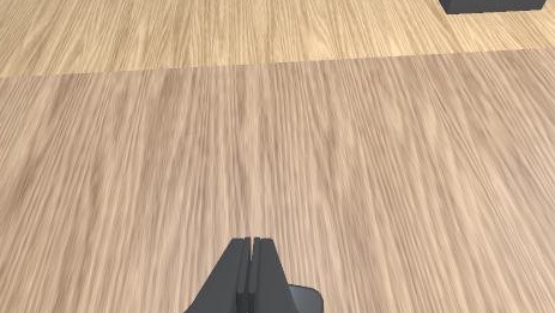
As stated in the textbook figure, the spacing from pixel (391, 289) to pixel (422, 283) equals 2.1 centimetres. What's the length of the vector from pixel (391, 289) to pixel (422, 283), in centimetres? 2.1 centimetres
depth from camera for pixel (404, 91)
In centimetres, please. 37.7 centimetres
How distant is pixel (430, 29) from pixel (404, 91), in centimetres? 172.3 centimetres
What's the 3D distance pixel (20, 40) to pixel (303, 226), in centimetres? 208.2 centimetres
